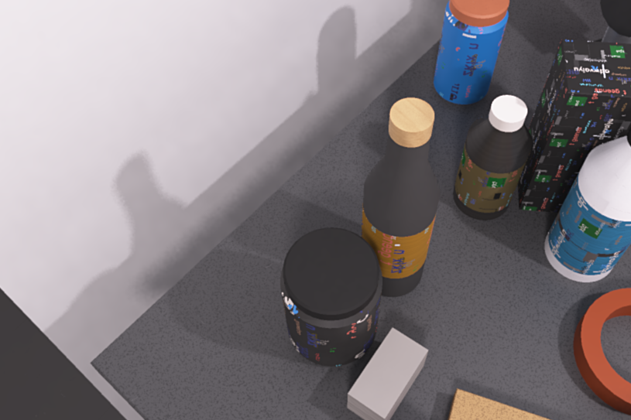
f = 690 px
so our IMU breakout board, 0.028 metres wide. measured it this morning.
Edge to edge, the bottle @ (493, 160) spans 0.056 metres.
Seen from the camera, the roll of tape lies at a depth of 0.571 metres.
